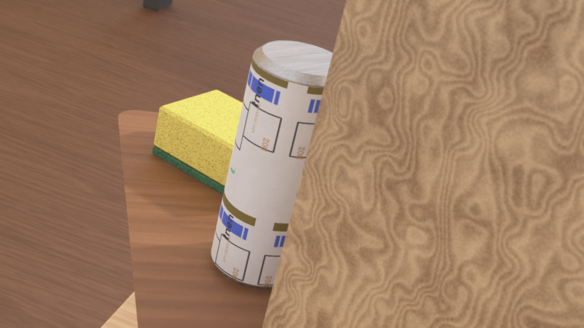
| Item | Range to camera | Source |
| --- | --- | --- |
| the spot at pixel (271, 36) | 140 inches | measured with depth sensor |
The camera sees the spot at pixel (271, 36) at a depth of 140 inches.
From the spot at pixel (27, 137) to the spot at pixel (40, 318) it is 30 inches.
